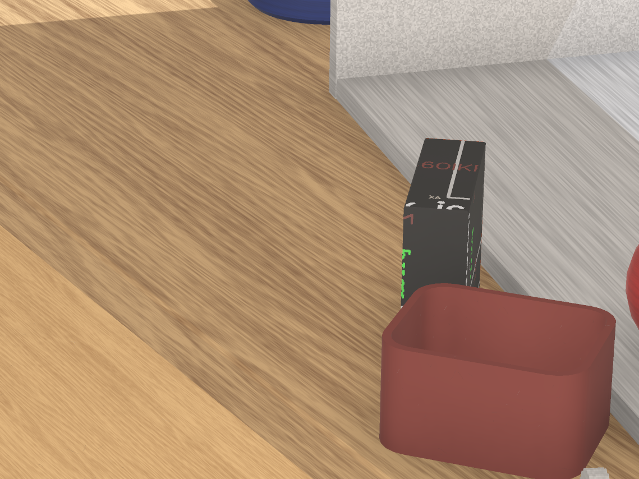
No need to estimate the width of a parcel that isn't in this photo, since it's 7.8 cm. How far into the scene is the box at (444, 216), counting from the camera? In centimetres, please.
115.6
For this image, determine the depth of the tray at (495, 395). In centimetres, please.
107.9
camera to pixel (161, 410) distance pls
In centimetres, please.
316.9
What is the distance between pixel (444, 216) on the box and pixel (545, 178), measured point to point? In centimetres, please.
21
